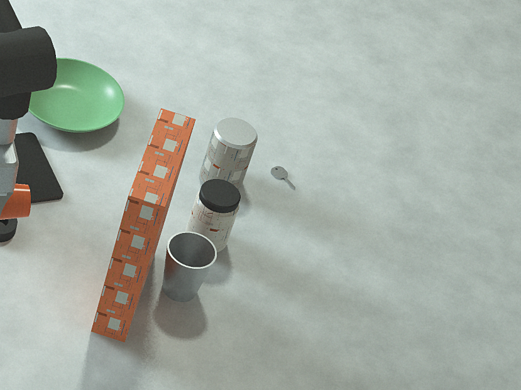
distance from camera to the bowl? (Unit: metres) ~2.7 m
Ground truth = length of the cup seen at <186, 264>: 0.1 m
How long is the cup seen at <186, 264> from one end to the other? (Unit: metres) 0.1 m
